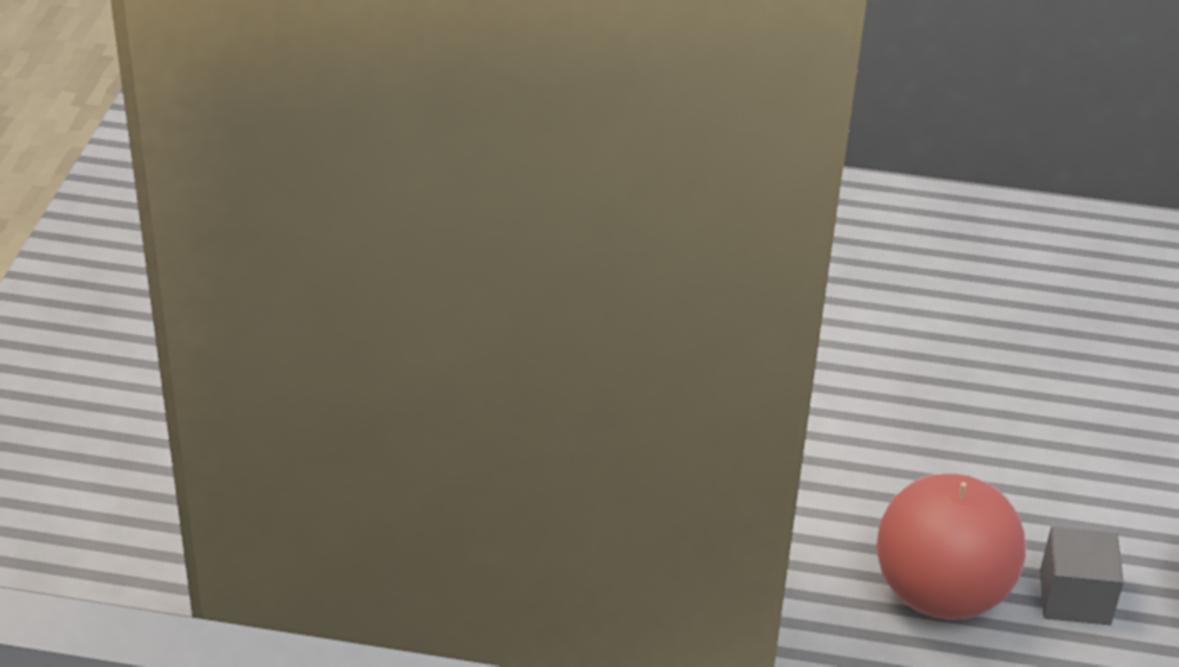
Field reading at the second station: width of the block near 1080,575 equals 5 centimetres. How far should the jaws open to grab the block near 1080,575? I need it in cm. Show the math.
Real span ≈ 5.0 cm (as stated)
Answer: 5.0 cm
